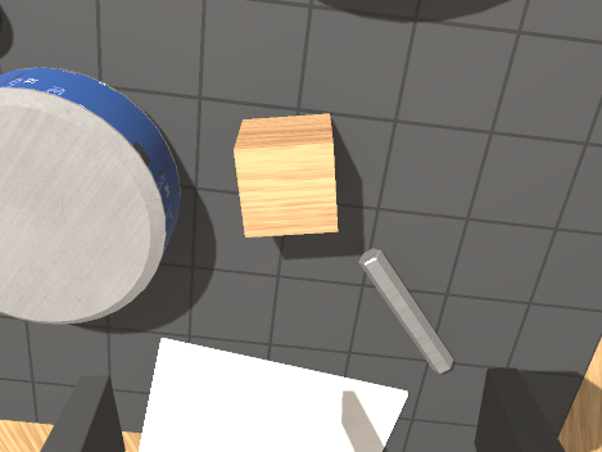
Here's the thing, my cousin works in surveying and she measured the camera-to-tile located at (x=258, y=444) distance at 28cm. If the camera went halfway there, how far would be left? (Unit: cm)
14cm

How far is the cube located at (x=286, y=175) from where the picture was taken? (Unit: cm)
19cm

